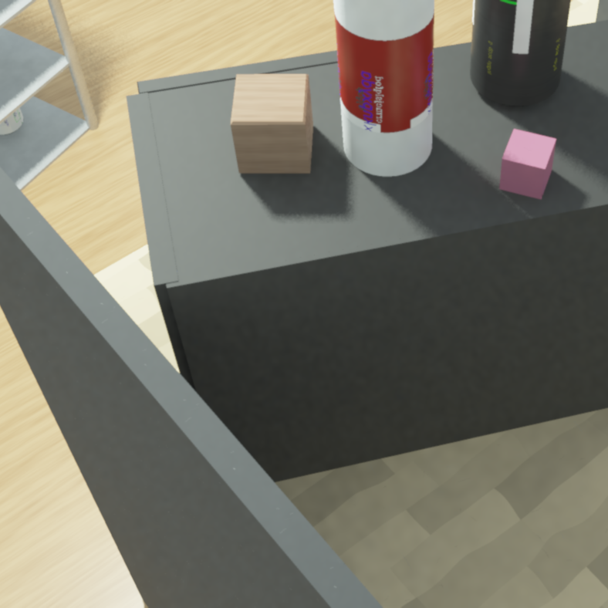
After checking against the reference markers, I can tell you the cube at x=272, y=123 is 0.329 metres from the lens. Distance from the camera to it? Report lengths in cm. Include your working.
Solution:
Distance from the camera = 32.9 cm, as given
There's nothing to calculate: the depth is 32.9 cm.
